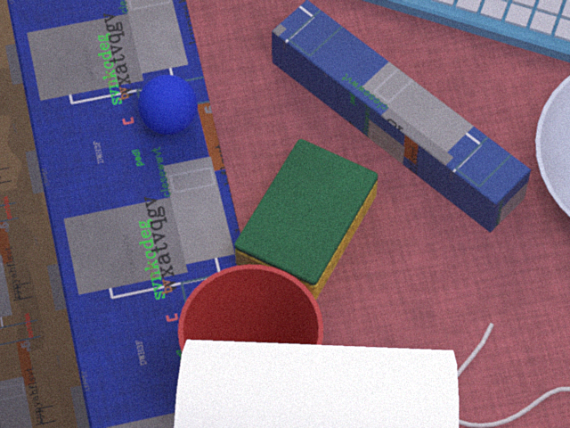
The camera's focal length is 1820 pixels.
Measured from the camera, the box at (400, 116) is 1.27 metres away.
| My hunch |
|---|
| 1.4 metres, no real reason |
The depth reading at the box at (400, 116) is 1.27 metres.
